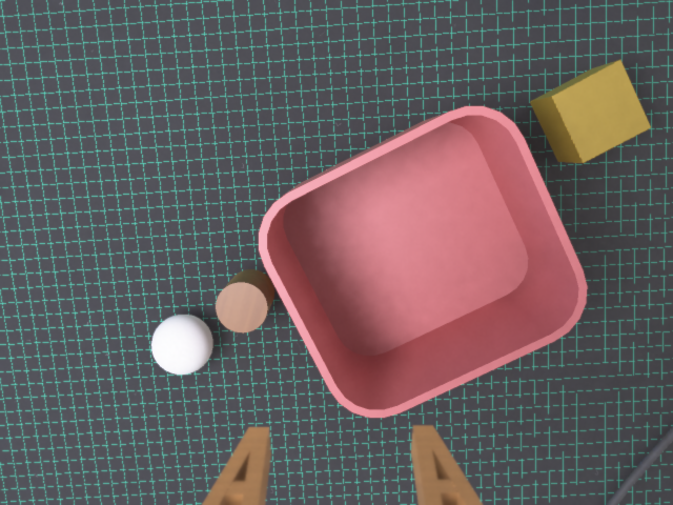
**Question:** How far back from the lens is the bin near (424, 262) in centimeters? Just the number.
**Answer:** 34.7

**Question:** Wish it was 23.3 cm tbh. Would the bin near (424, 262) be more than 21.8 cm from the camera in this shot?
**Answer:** yep

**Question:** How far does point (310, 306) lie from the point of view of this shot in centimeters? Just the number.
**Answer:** 31.5

